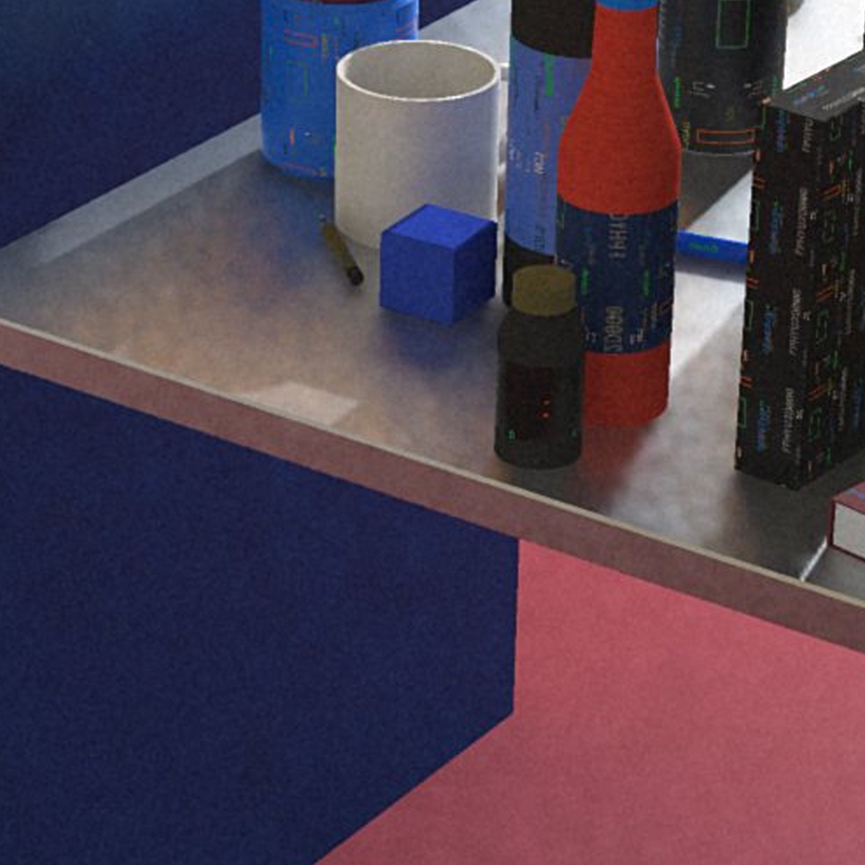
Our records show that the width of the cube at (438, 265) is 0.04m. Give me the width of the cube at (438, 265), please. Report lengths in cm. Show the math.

Real span ≈ 4.0 cm, as given
No estimate is needed, so the answer is 4.0 cm.
